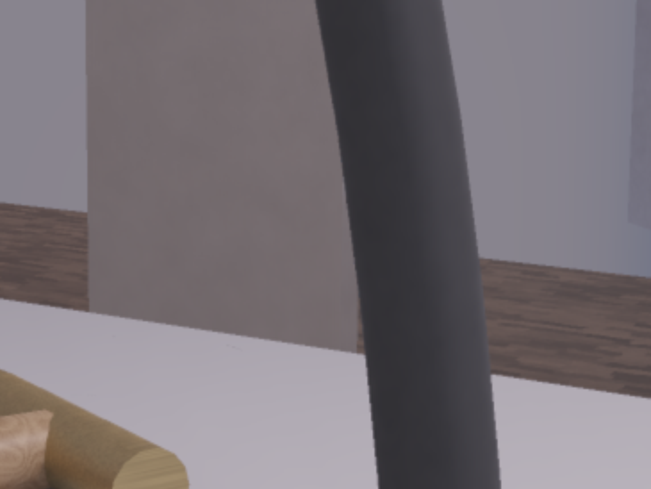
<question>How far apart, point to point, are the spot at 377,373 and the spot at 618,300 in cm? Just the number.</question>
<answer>458.9</answer>
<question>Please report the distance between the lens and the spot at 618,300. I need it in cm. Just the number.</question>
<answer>472.1</answer>
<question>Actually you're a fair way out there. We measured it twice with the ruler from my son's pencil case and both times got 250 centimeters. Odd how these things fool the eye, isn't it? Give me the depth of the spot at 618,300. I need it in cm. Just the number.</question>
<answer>250</answer>
